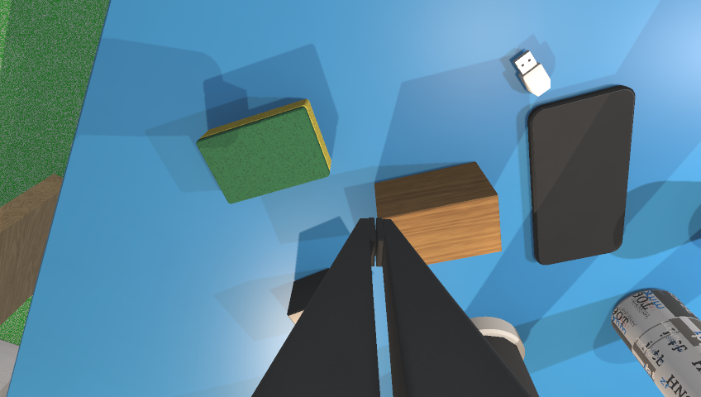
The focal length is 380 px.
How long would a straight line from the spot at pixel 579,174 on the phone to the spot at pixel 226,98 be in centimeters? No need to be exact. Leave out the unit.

29

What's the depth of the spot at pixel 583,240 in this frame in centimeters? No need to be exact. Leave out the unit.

35

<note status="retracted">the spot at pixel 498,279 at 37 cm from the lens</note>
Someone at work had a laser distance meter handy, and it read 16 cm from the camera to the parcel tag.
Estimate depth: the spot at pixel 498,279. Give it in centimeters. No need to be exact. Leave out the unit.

38

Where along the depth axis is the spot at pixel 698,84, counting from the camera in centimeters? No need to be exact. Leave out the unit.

29

